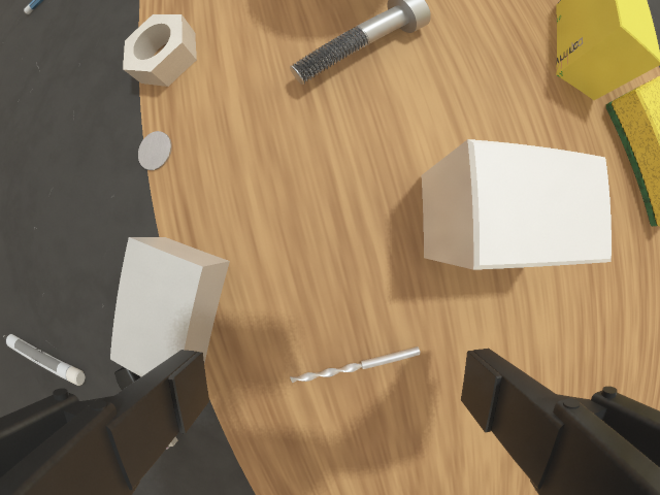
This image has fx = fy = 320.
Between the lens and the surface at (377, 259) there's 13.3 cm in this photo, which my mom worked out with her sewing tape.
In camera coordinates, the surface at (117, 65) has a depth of 13.5 cm.
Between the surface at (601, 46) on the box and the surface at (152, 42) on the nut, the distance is 22.7 cm.
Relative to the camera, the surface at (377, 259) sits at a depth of 13.3 cm.
